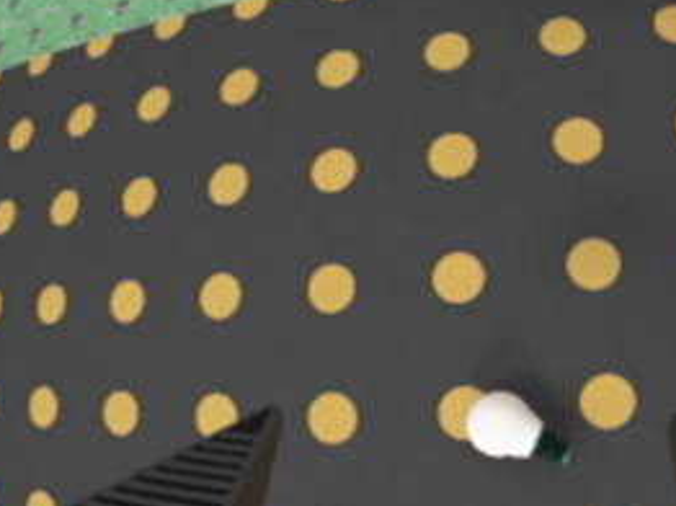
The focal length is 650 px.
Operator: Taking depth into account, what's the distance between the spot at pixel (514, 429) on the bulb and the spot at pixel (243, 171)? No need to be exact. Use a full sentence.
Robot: The direct distance between the spot at pixel (514, 429) on the bulb and the spot at pixel (243, 171) works out to 7 inches.
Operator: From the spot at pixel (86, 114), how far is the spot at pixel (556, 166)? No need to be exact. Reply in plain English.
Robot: Straight-line distance, the spot at pixel (86, 114) to the spot at pixel (556, 166): 11 inches.
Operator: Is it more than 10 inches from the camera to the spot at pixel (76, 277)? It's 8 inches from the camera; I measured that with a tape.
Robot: No.
